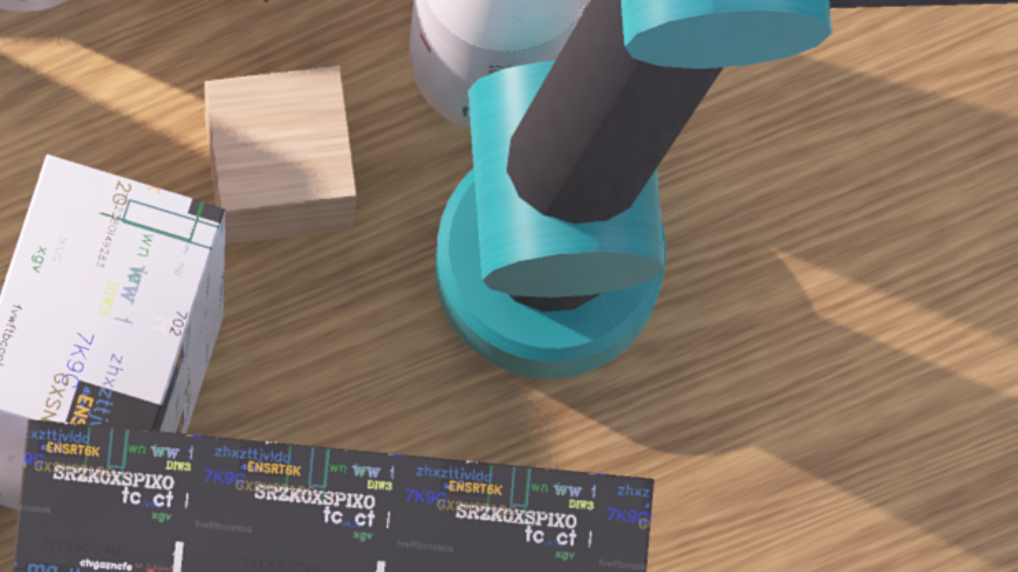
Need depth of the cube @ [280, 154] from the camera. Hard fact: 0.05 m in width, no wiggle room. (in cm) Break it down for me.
Actual size = 5.0 cm (from the question)
Endpoints: (212, 163), (349, 146)
Size in the image = sqrt((349 - 212)^2 + (163 - 146)^2) = 138 px
Focal length ≈ 6900 px
Distance from the camera = focal length * actual size / size in the image = 6900 * 5.0 / 138 = 250.0 cm
